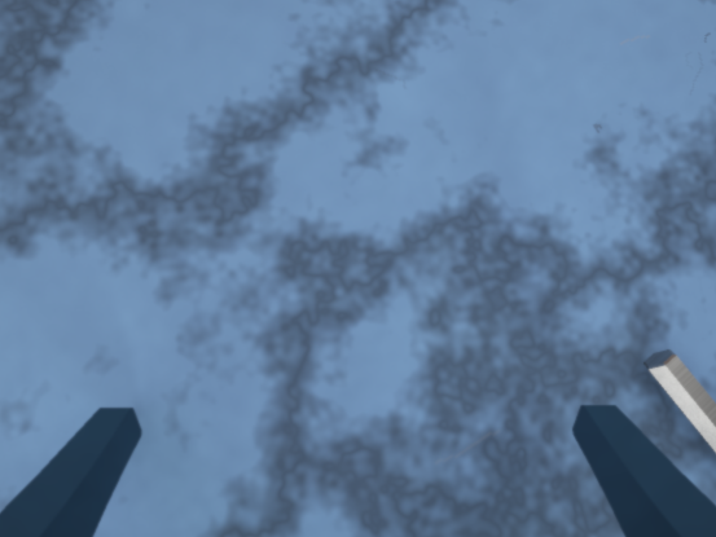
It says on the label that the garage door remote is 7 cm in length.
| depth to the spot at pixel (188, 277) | 11 cm |
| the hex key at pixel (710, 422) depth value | 11 cm |
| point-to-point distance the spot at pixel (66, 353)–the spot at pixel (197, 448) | 4 cm |
